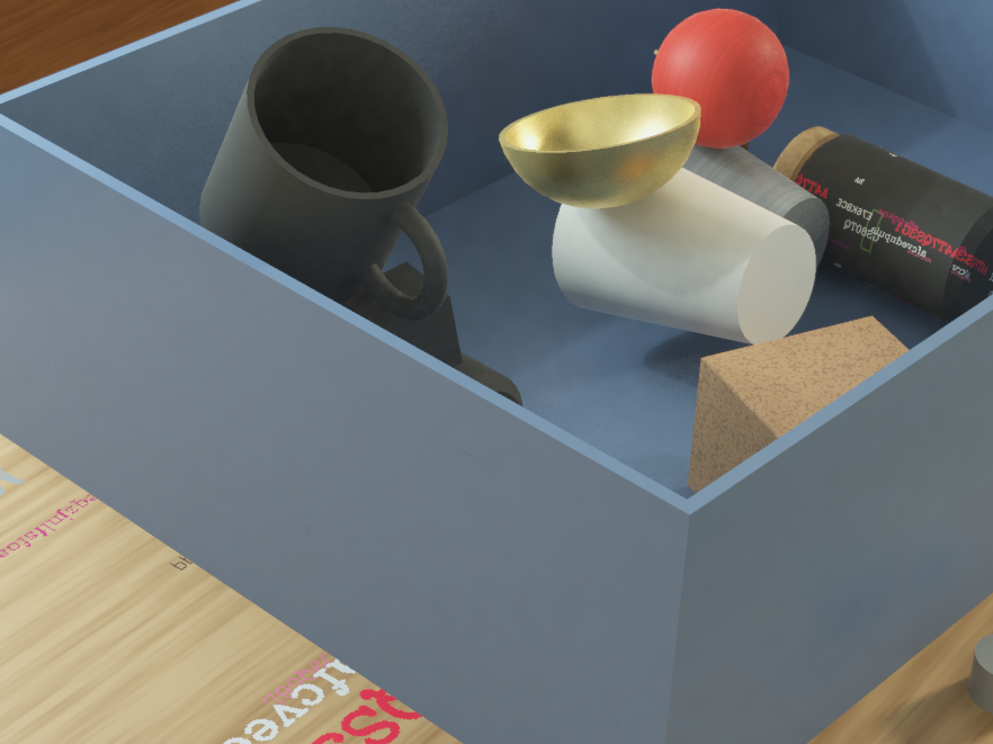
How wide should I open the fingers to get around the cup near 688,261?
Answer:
roughly 2.8 inches
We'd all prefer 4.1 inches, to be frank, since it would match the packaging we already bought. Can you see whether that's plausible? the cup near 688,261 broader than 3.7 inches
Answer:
nope
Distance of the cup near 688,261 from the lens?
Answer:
roughly 45.9 inches
